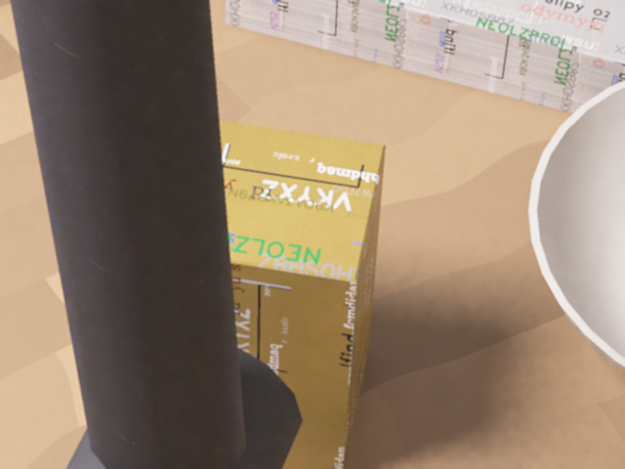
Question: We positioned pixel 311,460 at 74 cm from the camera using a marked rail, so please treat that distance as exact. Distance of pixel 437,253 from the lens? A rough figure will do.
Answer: Approx. 82 cm

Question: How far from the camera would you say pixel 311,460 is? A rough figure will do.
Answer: 74 cm

